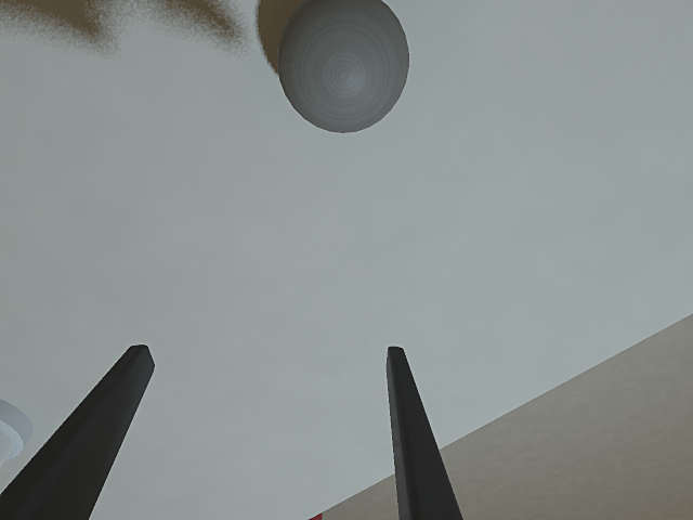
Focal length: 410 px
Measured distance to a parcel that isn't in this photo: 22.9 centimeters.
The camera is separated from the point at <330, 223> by 29.6 centimeters.
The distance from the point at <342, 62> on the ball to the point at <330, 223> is 13.4 centimeters.
